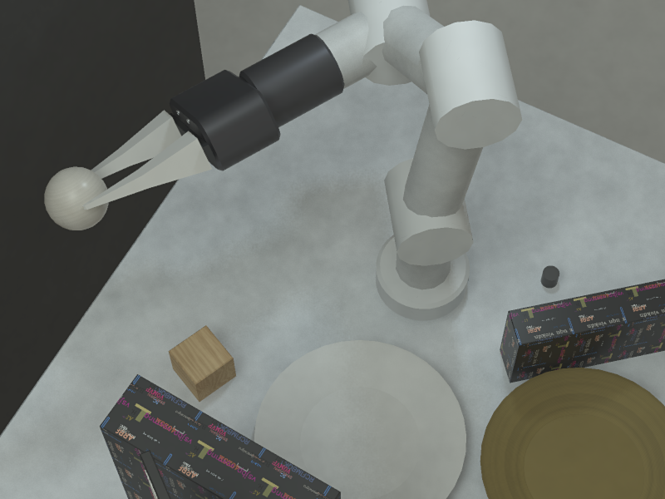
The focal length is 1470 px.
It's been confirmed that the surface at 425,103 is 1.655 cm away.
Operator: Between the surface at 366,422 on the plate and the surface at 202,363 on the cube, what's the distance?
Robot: approx. 0.174 metres
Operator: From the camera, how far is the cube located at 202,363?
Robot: approx. 1.453 metres
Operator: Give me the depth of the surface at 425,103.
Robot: It looks closer to 1.655 metres, so I'd double-check that 1.655 cm.
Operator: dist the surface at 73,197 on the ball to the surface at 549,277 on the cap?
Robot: approx. 0.519 metres
